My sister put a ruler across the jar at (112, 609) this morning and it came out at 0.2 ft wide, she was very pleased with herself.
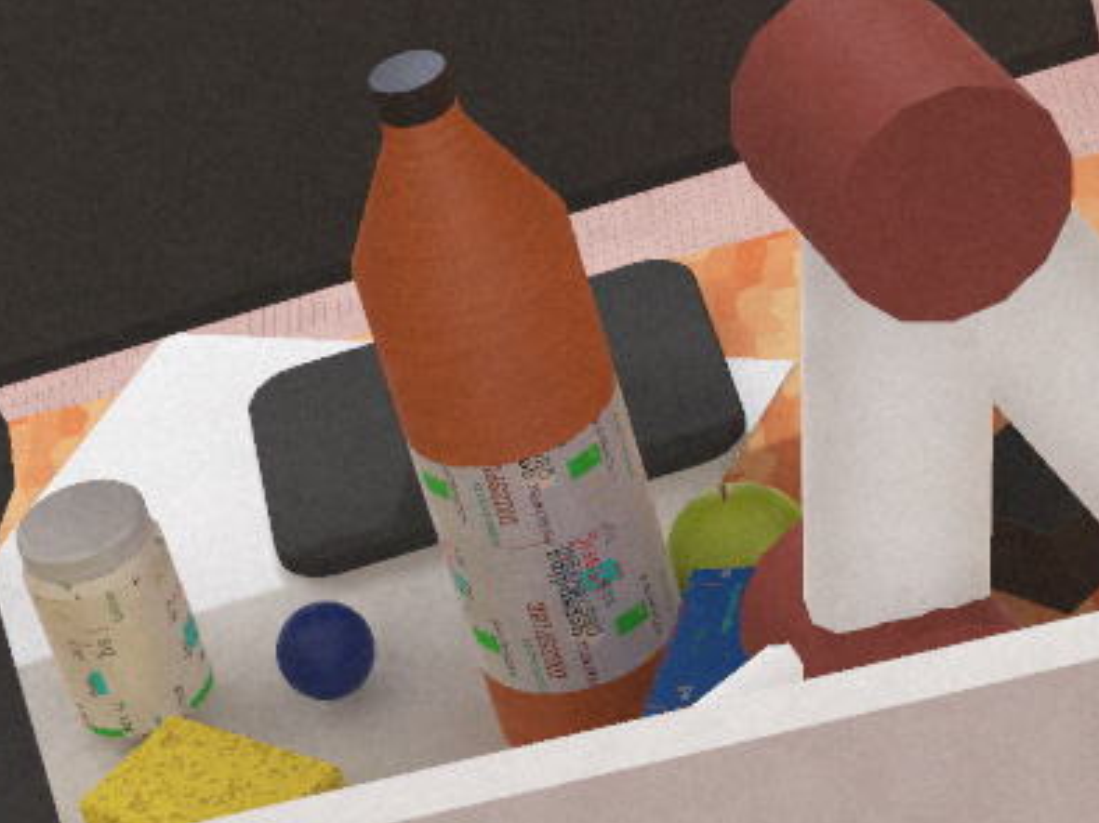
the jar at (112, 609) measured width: 0.2 ft
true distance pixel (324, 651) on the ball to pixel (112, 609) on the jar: 0.3 ft
